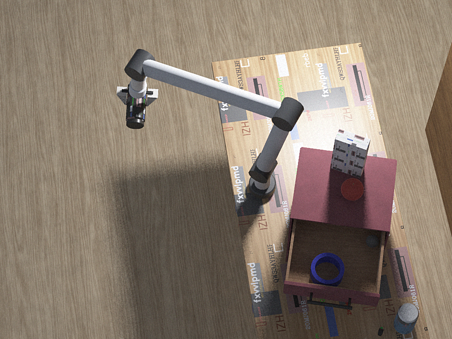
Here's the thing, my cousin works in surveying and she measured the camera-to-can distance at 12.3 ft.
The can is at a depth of 12.3 ft.
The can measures 0.2 ft across.
